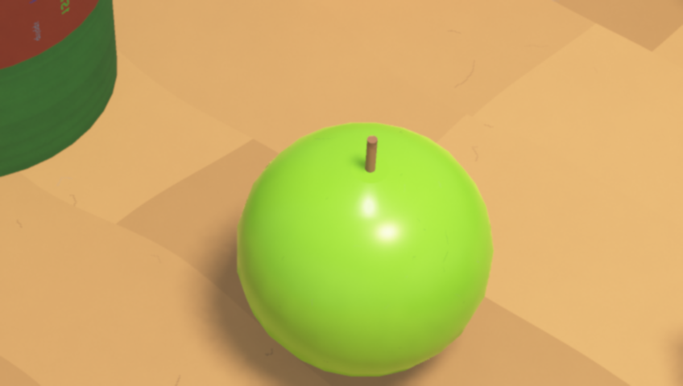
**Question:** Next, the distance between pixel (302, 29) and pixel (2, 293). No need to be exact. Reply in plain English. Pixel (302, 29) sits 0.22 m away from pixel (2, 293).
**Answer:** Straight-line distance, pixel (302, 29) to pixel (2, 293): 0.22 m.

